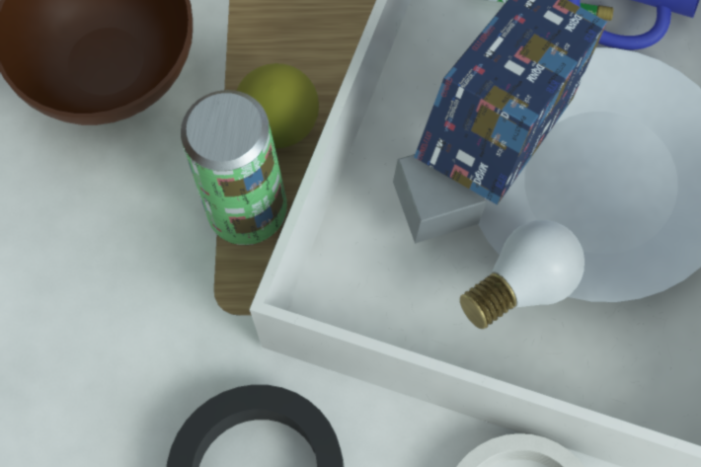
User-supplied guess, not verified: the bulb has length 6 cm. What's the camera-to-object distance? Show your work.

True span ~ 8.3 cm
Endpoints: (477, 327), (572, 232)
Apparent span = sqrt((572 - 477)**2 + (327 - 232)**2) = 134 px
Focal length ~ 1880 px
Depth = focal length * true span / apparent span = 1880 * 8.3 / 134 = 116.4 cm
